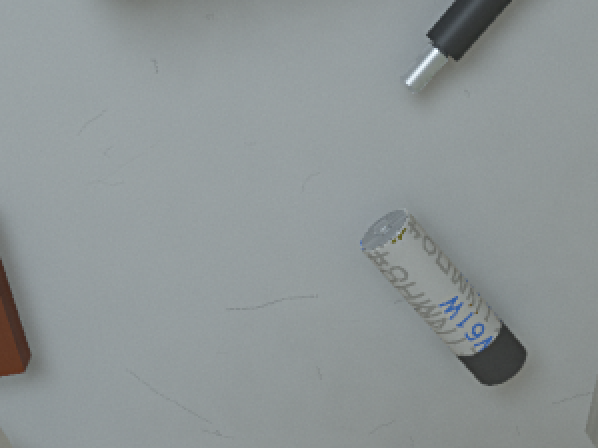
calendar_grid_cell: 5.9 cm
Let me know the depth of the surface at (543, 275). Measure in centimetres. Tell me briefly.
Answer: The distance between the lens and the surface at (543, 275) is 22.1 cm.
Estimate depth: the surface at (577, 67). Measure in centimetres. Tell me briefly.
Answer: The surface at (577, 67) sits 20.2 cm from the camera.
